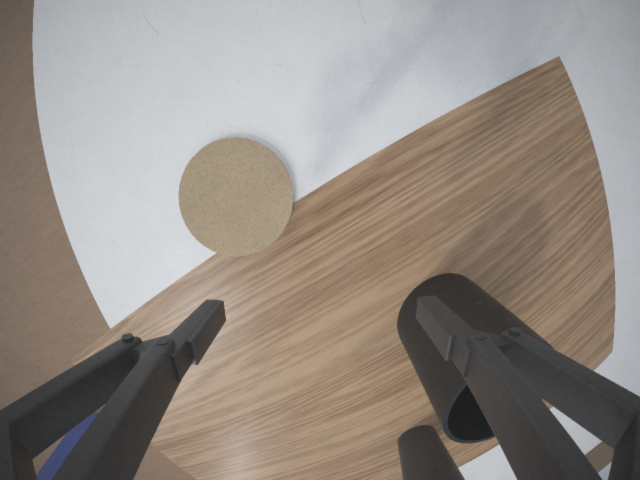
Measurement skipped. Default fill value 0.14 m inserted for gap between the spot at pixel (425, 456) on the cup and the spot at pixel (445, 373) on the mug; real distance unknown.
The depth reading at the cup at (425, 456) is 0.23 m.
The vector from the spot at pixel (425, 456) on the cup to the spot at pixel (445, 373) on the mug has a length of 0.17 m.
